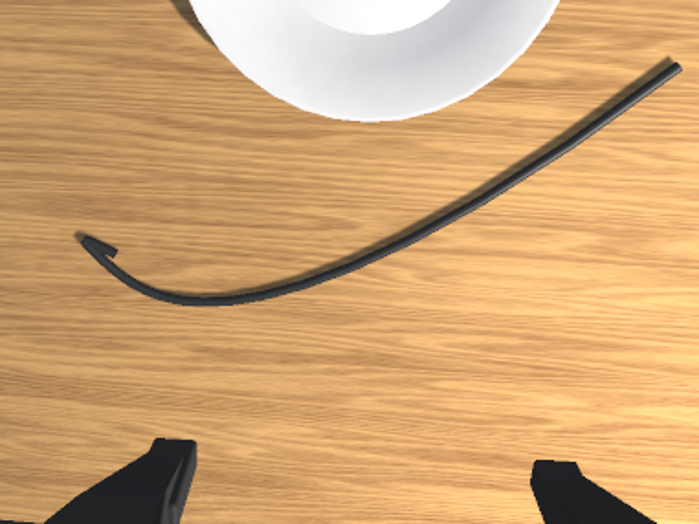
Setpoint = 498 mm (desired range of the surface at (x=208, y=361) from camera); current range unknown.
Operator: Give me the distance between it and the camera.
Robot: 442 mm from the camera.
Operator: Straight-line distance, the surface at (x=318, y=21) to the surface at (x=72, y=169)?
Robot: It's about 169 mm.
